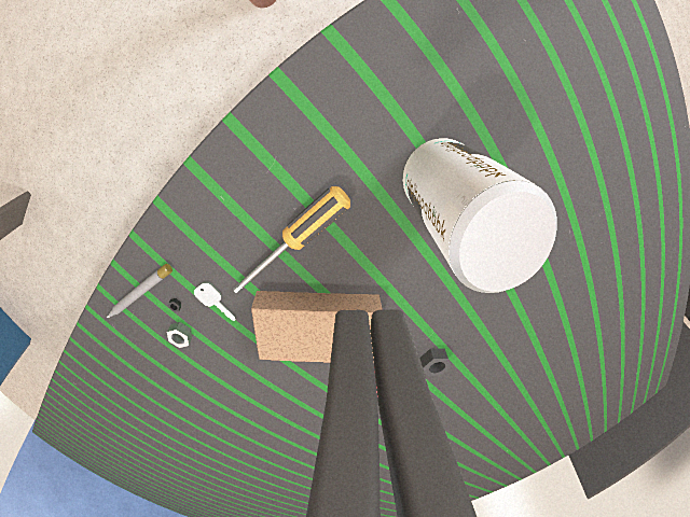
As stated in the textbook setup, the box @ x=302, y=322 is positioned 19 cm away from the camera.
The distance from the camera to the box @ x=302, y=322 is 19 cm.
